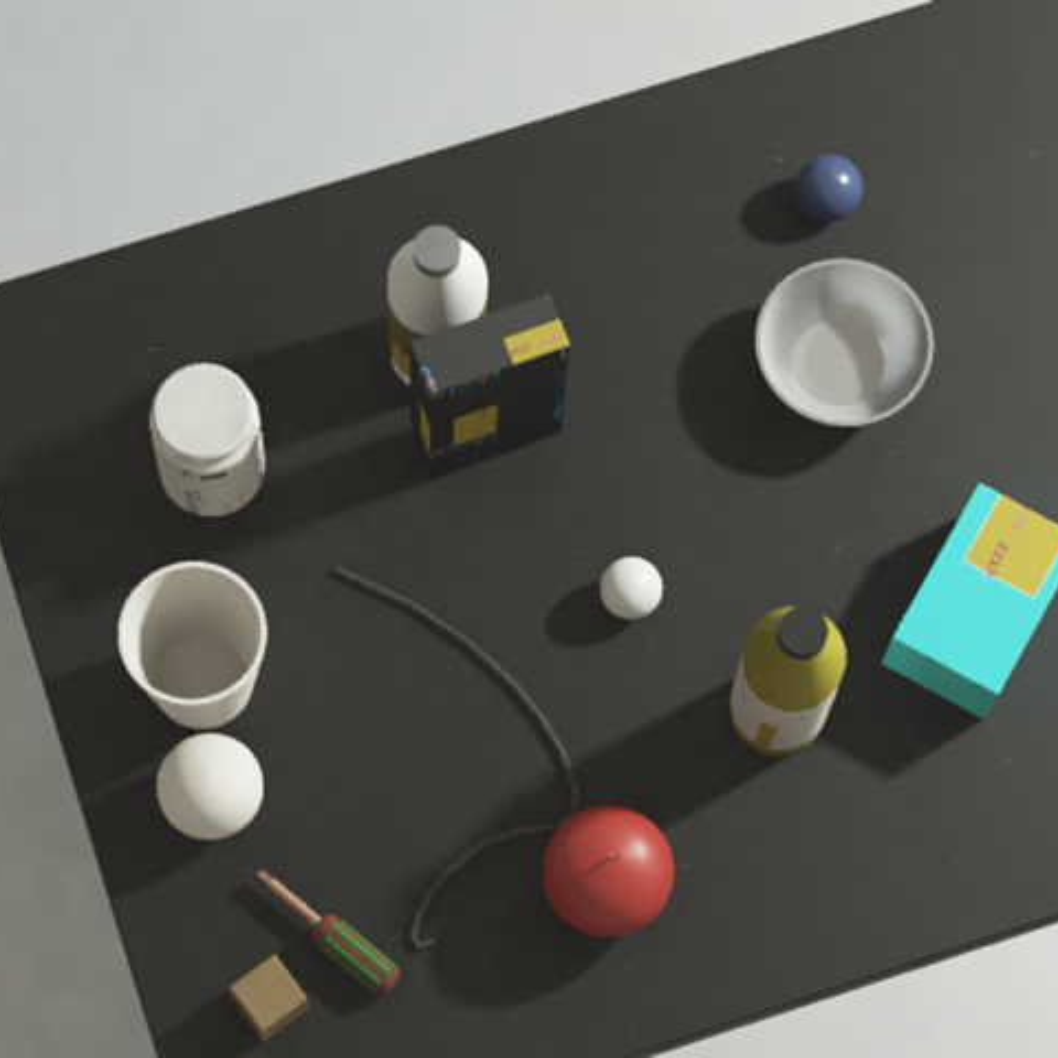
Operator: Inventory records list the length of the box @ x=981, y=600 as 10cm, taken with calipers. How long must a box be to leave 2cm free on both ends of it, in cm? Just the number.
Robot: 14
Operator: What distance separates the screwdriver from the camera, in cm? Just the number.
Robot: 184
